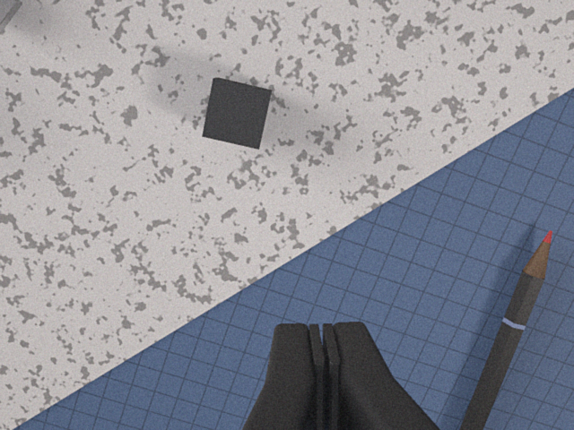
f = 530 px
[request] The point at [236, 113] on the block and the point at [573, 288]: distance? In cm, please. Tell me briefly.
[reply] Roughly 15.2 cm in a straight line.
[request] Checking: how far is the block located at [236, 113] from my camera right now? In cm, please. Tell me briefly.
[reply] 17.2 cm from the camera.
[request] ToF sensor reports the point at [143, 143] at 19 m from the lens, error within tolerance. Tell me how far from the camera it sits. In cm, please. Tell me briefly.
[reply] About 19.3 cm, going by the photo. Is 19 m a typo?
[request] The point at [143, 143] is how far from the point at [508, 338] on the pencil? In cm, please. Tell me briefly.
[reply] Somewhere around 15.9 cm.
